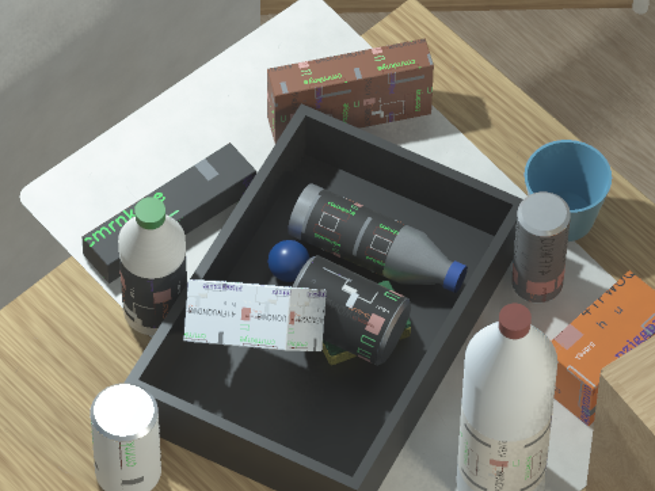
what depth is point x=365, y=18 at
roughly 5.38 m
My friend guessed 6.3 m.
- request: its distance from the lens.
roughly 5.38 m
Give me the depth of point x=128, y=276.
roughly 4 m
